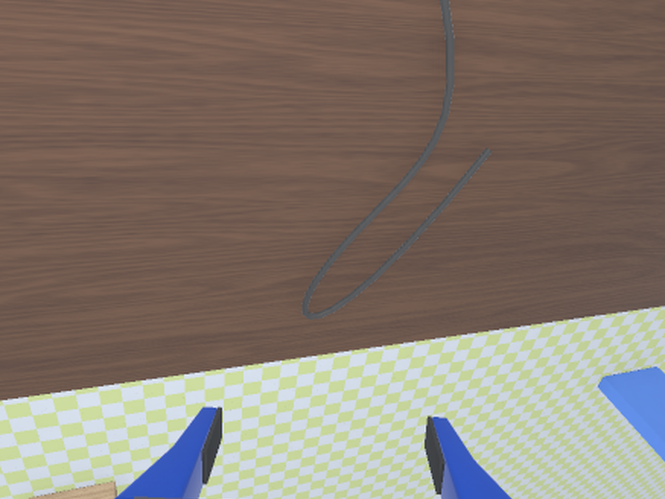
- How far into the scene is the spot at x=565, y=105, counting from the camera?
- ~39.4 cm
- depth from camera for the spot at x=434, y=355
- ~166.9 cm
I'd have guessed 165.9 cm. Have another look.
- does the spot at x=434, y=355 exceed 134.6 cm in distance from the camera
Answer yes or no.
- yes
